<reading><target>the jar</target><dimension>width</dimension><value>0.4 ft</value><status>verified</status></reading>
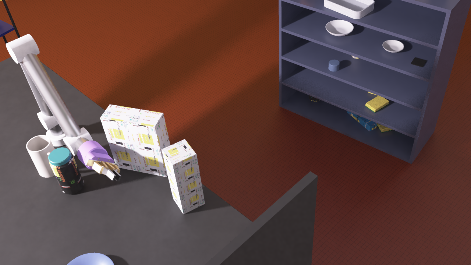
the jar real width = 0.4 ft
